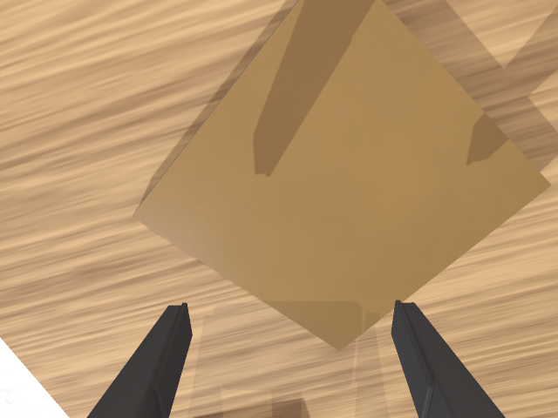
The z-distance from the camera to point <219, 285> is 16.3 cm.
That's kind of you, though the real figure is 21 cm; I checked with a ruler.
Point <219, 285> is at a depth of 21 cm.
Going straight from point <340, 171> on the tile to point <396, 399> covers 17.3 cm.
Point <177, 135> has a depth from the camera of 17.2 cm.
